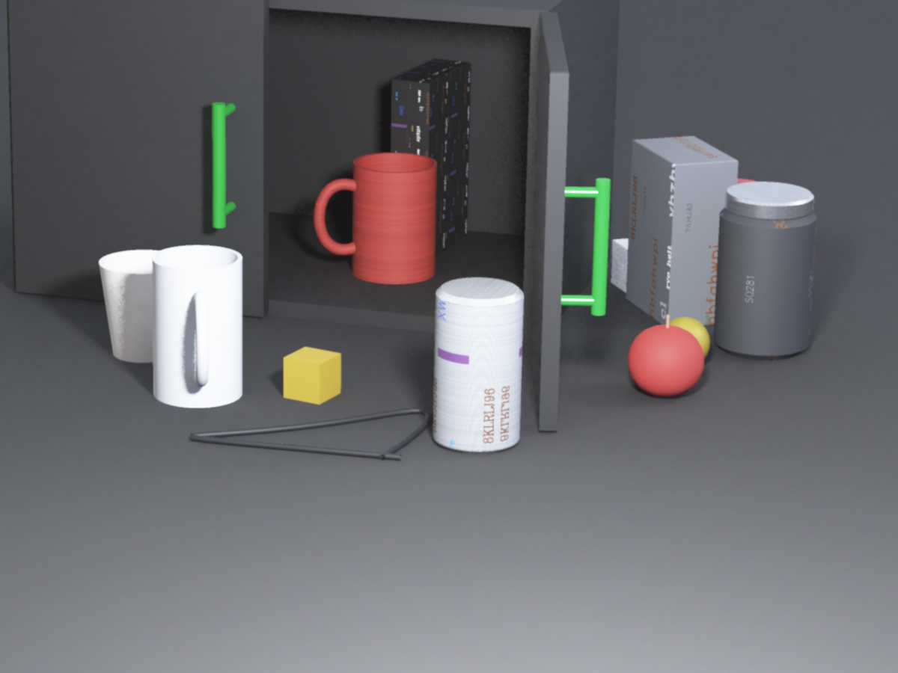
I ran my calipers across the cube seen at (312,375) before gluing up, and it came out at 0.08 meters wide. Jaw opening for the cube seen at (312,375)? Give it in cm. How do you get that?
Real span = 8.0 cm (your figure)
So the width is 8.0 cm.
